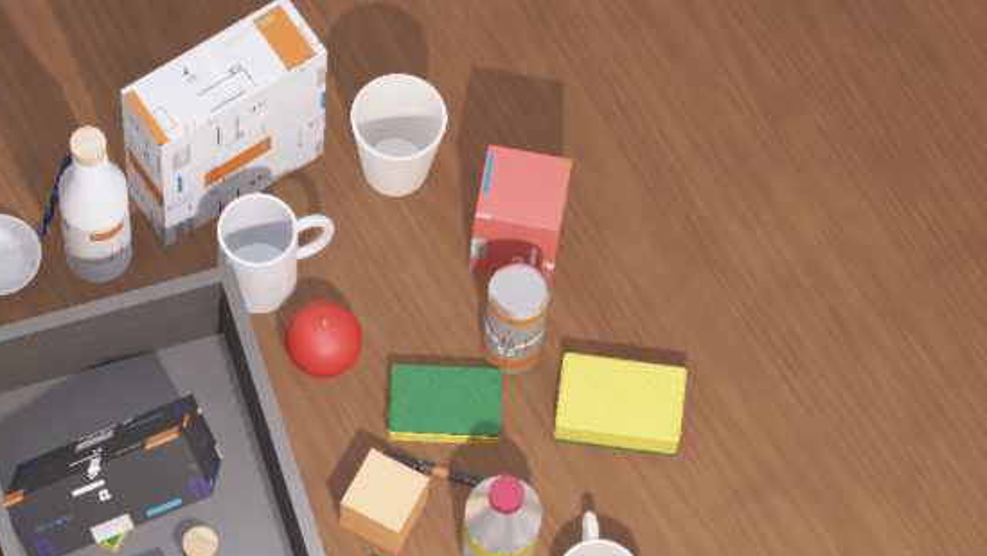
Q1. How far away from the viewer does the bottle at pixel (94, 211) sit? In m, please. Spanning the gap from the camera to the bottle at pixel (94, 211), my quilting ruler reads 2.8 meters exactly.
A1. 2.8 meters

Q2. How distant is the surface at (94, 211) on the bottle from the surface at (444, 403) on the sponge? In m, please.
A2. 0.29 meters

